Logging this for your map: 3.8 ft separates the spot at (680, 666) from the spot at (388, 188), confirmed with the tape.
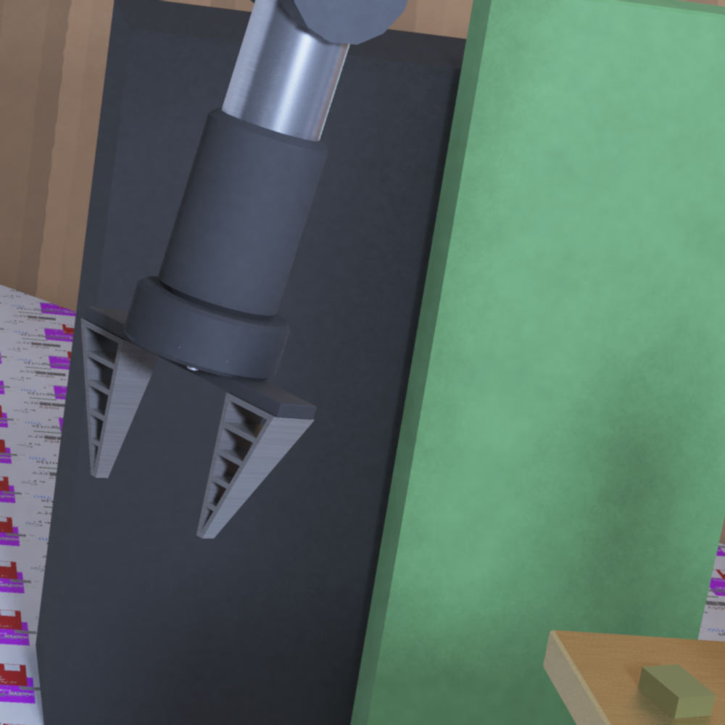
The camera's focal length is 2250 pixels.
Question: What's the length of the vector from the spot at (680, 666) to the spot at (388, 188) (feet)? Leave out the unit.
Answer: 3.8

